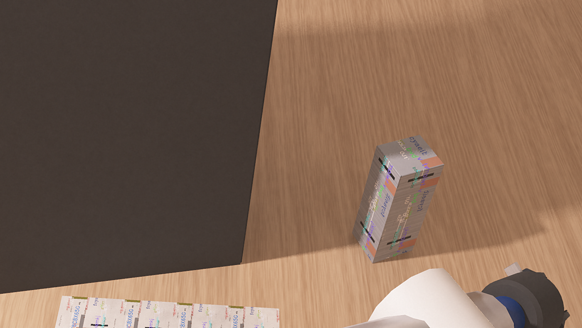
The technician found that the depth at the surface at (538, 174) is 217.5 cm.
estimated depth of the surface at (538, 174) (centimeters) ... 217.5
